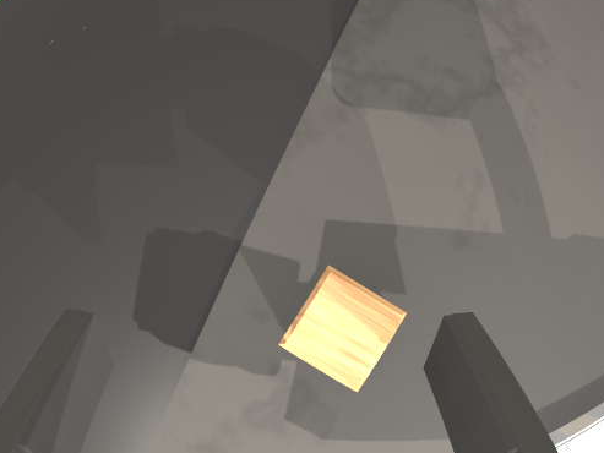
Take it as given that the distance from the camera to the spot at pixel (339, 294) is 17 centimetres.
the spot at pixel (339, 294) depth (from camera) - 17 centimetres.
